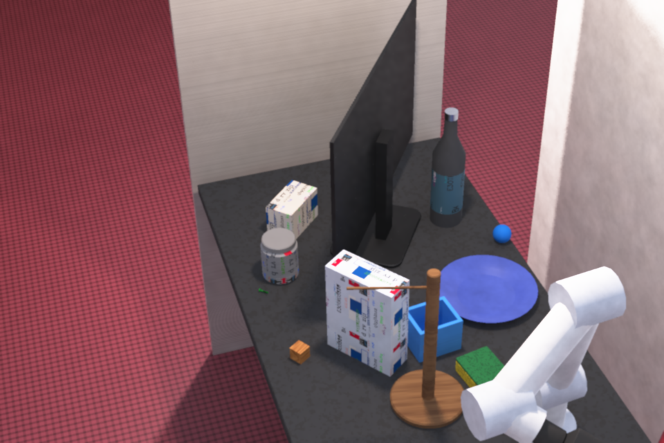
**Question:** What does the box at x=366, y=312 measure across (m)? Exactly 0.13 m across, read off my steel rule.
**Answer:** 0.13 m wide.

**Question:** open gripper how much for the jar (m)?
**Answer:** 0.06 m

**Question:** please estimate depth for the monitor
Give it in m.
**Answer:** 1.81 m from the camera.

